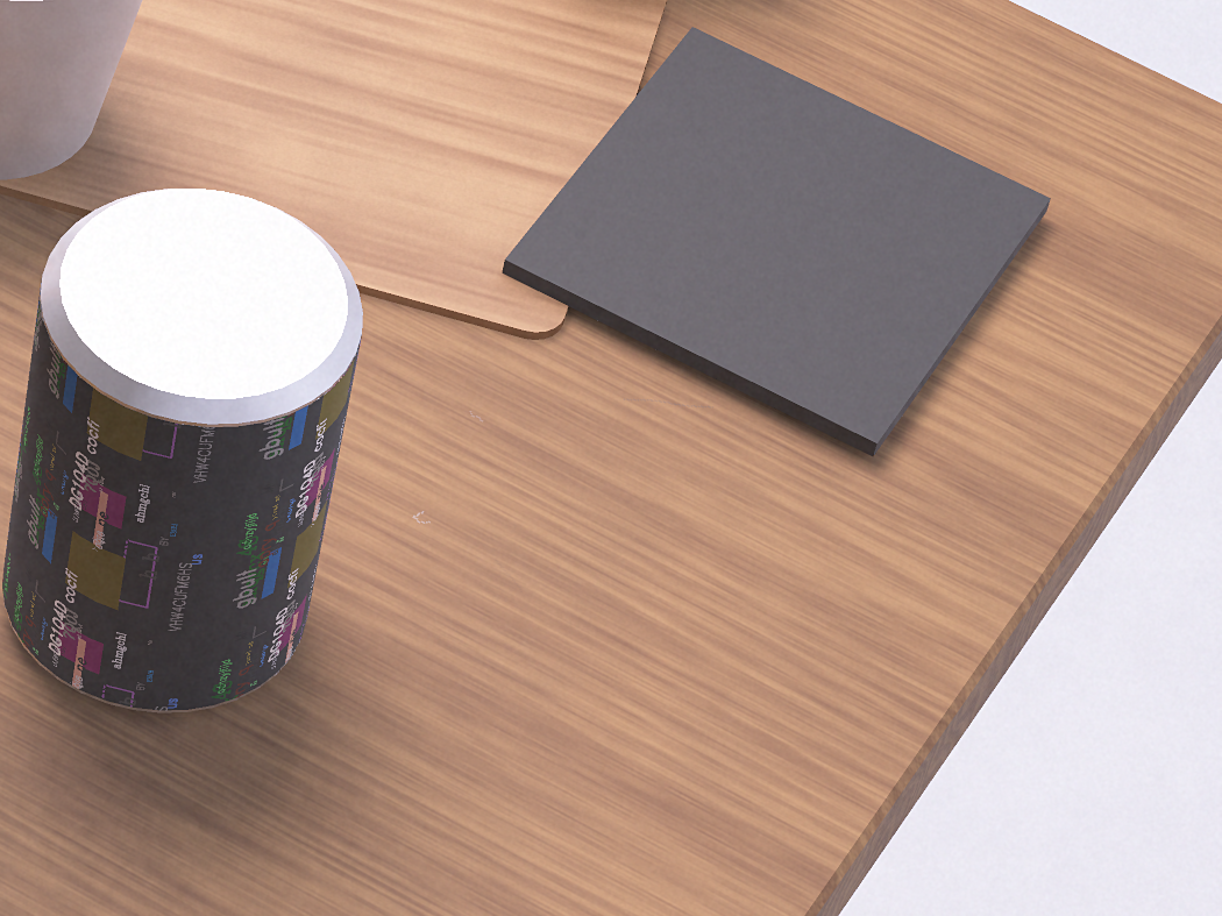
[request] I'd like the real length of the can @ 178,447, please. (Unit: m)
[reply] Maybe 0.13 metres.
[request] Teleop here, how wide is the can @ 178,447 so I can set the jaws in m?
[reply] That'd be about 0.07 metres.
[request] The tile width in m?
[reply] 0.11 metres or so.
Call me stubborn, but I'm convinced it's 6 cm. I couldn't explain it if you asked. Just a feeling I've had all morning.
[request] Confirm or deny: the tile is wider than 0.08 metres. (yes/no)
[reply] yes
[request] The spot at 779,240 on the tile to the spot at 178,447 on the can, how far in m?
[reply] approx 0.25 metres
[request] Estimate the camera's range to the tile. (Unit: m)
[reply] Depth: 1.47 metres.
